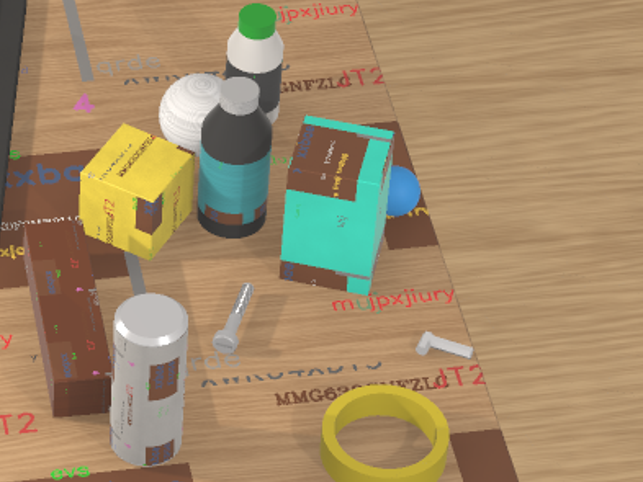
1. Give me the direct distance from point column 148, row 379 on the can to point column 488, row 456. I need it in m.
~0.27 m
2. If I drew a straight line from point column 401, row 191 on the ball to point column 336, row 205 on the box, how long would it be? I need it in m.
~0.11 m
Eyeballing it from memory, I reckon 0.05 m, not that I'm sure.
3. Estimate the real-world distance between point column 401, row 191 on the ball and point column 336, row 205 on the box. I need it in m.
~0.11 m
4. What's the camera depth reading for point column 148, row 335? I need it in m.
~2.56 m
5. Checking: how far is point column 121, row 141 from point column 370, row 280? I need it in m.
~0.22 m
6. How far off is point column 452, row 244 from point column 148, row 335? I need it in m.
~1.28 m
